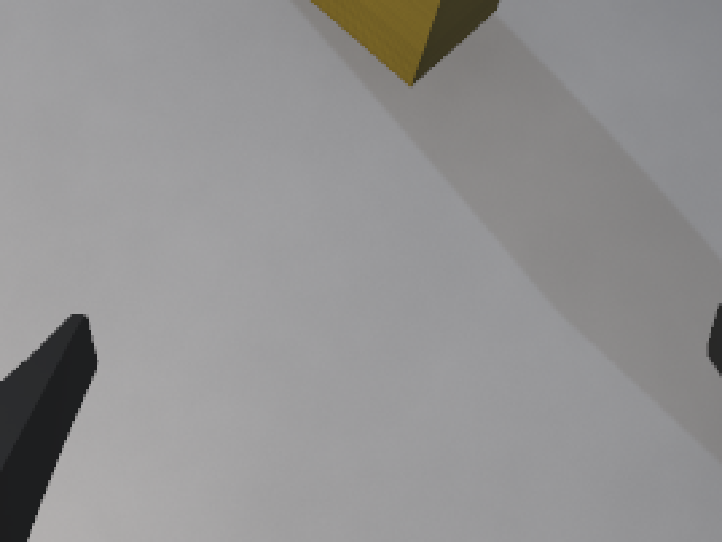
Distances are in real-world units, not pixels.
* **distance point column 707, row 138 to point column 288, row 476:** 15 cm.
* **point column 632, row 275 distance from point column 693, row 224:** 3 cm.
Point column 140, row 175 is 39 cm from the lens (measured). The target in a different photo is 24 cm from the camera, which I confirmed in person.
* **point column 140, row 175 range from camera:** 39 cm.
